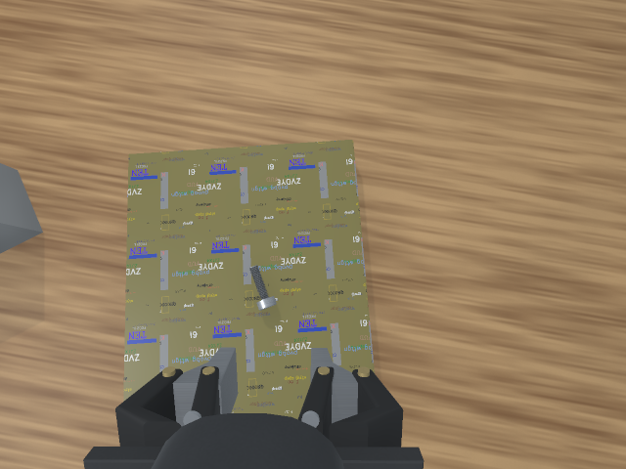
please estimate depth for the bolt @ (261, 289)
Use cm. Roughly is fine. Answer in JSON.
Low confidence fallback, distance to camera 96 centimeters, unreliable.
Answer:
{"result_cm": 22}
